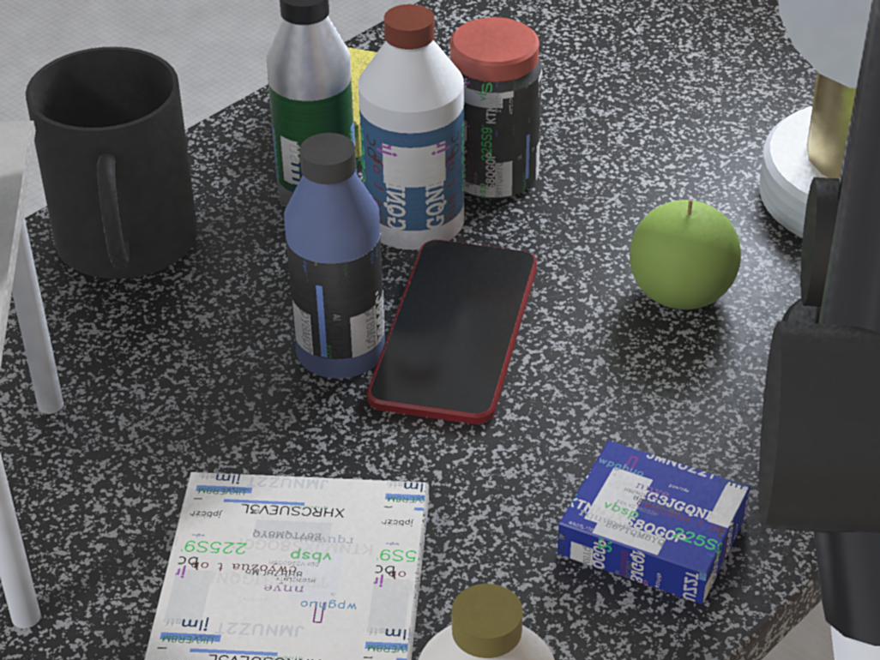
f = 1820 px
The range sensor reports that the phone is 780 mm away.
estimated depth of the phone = 780 mm
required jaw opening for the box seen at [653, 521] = 61 mm
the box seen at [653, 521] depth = 684 mm
